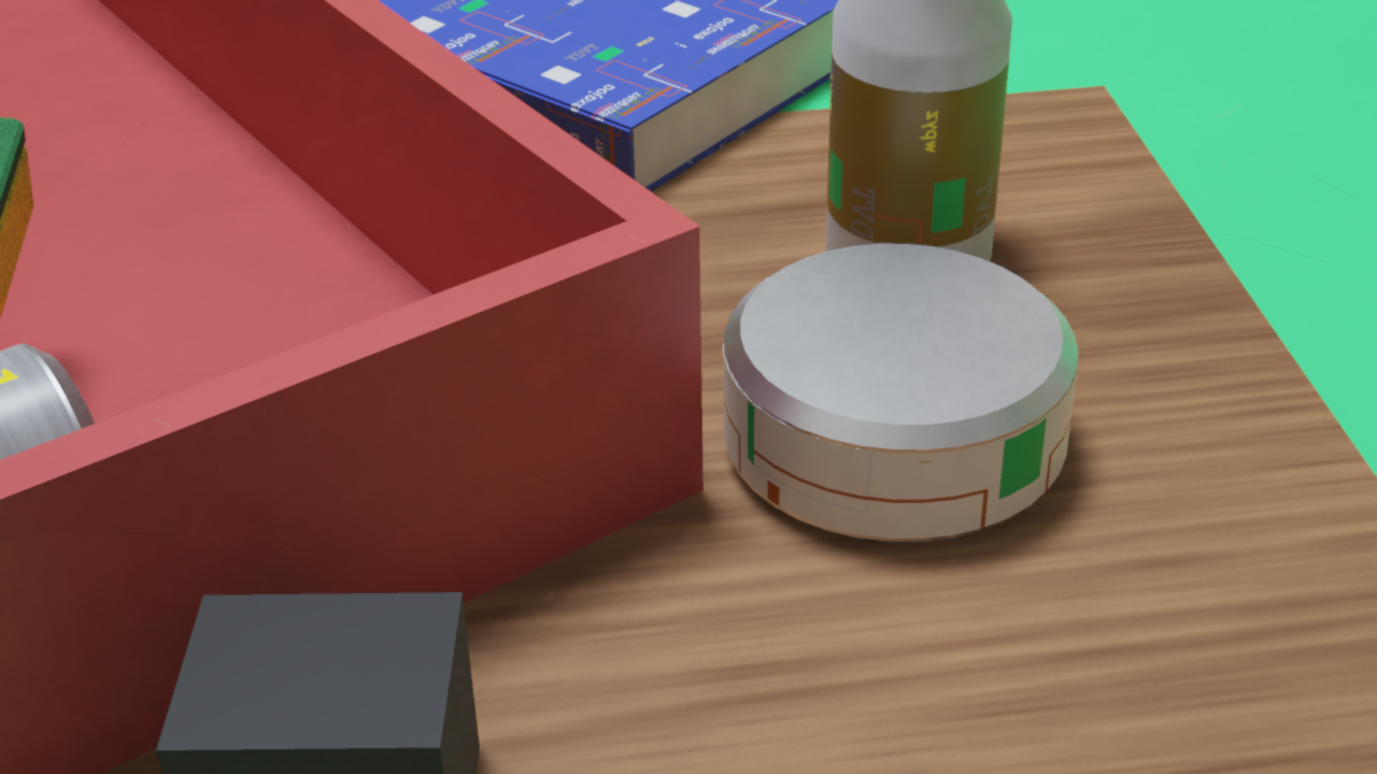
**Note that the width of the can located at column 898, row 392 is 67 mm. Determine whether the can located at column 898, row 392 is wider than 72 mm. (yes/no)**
no

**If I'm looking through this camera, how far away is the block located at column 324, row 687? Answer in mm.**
291

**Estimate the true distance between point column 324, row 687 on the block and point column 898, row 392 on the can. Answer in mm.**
126

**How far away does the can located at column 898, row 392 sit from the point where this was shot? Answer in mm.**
361

